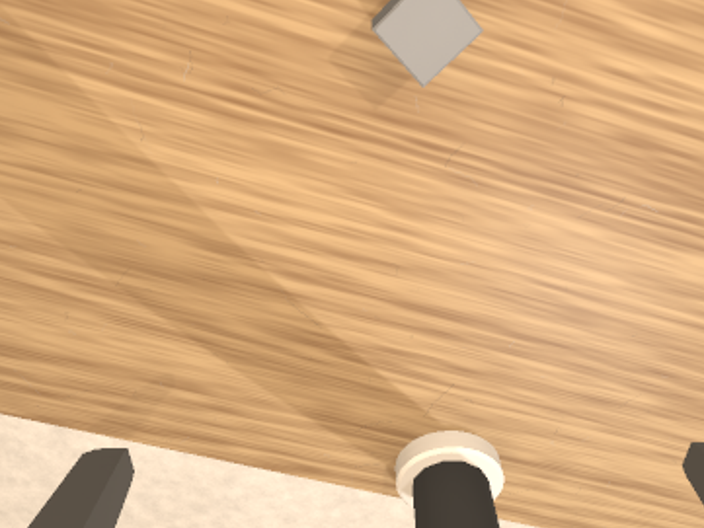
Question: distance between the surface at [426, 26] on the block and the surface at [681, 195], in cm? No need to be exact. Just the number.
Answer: 20

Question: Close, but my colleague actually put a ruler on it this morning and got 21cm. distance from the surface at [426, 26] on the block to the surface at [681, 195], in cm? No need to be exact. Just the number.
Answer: 21

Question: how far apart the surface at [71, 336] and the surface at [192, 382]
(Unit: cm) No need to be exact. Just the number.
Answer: 10

